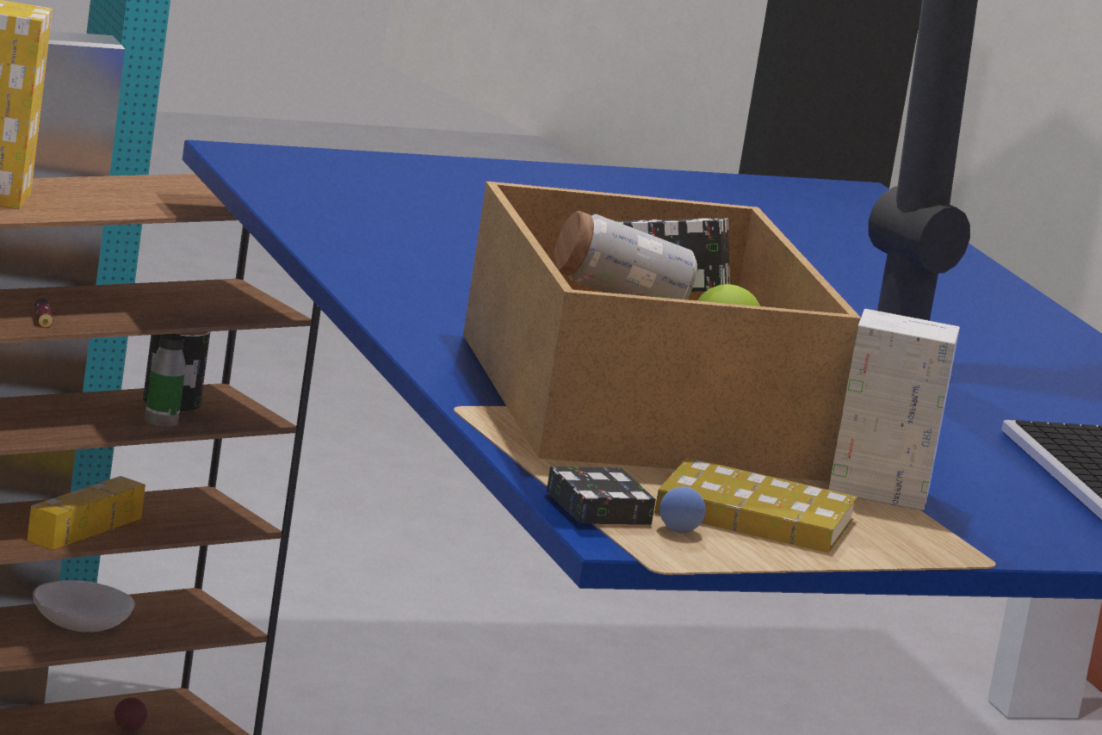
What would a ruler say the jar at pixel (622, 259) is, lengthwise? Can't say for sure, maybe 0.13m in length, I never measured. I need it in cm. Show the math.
Depth: about 403.2 cm
Edge pixels: (558, 237), (691, 288)
Span in the image = sqrt((691 - 558)^2 + (288 - 237)^2) = 142 px
Focal length: about 4000 px
Actual span = depth * span in the image / focal length = 403.2 * 142 / 4000 = 14.3 cm
